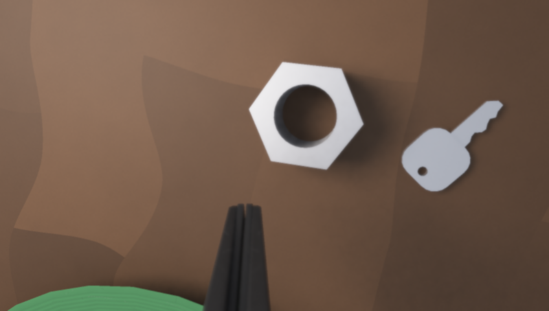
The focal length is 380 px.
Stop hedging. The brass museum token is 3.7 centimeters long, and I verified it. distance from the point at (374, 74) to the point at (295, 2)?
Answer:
about 4.5 centimeters
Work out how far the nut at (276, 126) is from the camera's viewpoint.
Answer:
about 15.1 centimeters
